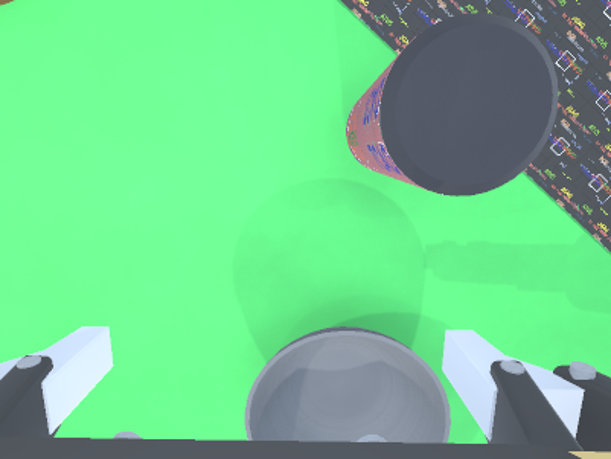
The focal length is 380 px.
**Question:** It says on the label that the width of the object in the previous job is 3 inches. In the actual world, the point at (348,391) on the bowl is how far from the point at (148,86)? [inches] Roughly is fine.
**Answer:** 10 inches.

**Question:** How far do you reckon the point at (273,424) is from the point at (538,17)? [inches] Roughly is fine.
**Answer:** 49 inches.

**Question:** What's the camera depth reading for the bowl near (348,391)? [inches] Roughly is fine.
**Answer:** 11 inches.

